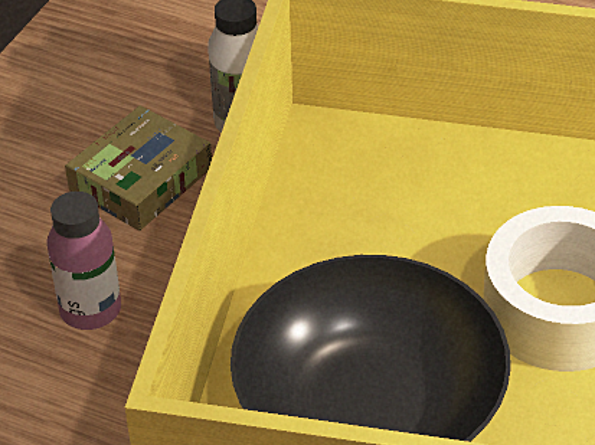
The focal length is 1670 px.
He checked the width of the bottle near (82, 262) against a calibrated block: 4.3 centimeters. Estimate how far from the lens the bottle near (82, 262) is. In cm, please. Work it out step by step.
Actual span = 4.3 cm (given)
Endpoints: (50, 265), (114, 255)
Span in the image = √((114 - 50)² + (265 - 255)²) = 65 px
Depth = focal length · actual span / span in the image = 1670 · 4.3 / 65 = 110.5 cm
